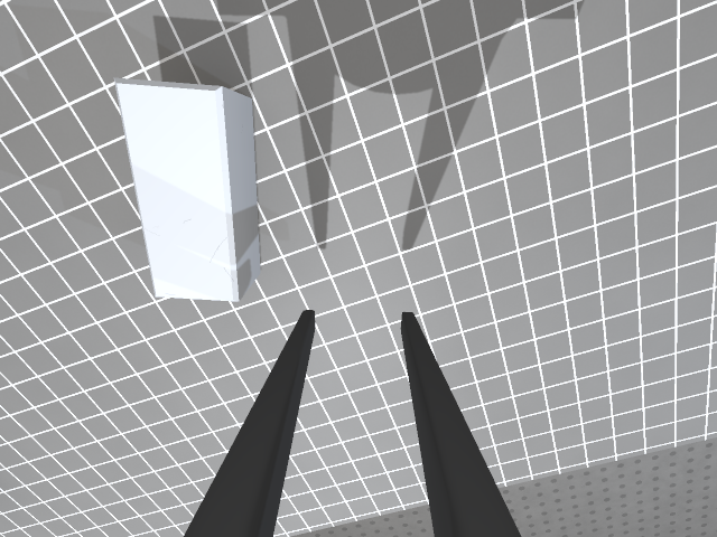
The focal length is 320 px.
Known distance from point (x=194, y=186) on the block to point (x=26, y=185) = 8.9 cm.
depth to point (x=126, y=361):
16.1 cm
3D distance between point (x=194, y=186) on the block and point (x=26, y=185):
8.9 cm
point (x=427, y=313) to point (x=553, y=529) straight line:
168.7 cm
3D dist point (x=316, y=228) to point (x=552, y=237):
10.2 cm
